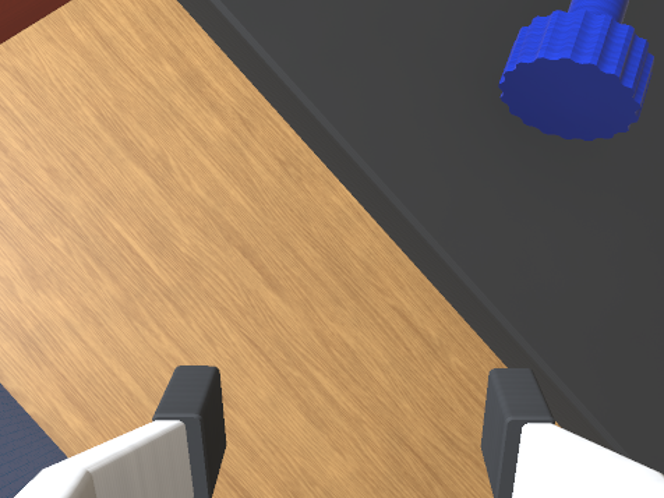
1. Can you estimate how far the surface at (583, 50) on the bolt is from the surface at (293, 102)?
10 cm
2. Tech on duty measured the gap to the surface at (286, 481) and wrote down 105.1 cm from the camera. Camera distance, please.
105.1 cm
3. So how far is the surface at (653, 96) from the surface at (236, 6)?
16.9 cm
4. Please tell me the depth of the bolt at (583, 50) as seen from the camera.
19.2 cm
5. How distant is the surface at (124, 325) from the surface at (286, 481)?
37.4 cm
